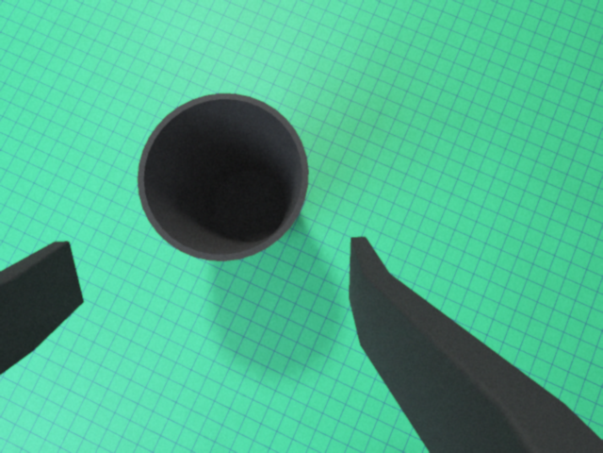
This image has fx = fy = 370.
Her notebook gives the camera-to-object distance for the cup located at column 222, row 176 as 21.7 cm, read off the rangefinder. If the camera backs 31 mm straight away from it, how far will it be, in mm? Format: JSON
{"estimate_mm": 248}

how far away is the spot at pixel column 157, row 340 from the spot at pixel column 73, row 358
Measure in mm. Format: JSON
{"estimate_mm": 49}

